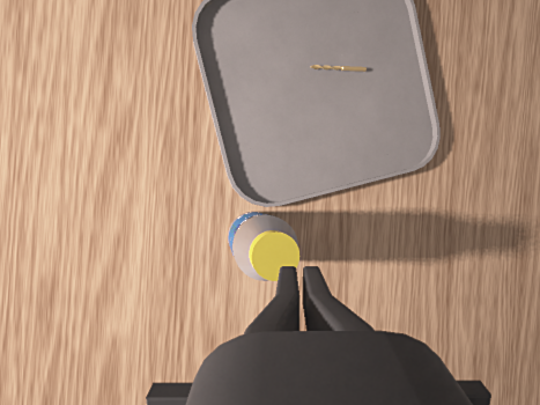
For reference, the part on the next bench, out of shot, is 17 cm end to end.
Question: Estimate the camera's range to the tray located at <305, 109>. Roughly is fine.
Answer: Close to 33 cm.

